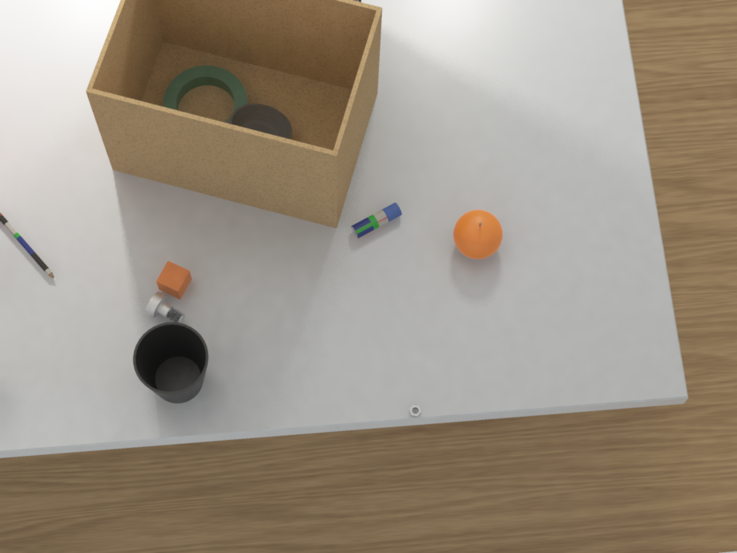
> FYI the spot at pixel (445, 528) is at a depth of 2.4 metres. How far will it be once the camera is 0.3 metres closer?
2.1 metres
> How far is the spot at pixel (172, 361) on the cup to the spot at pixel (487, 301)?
0.4 metres
